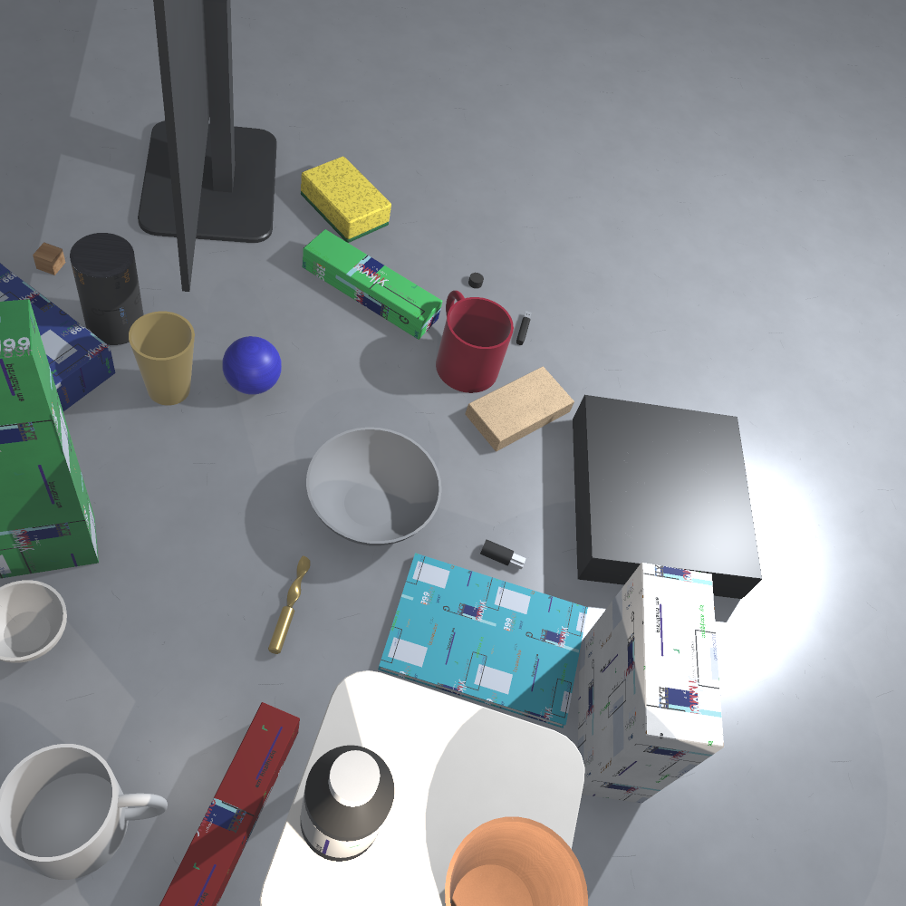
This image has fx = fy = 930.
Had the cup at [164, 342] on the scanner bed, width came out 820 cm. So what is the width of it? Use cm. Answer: I think there's been a mix-up: it looks like 6.2 cm, not 820 cm.
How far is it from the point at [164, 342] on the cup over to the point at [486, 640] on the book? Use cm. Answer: about 48.4 cm
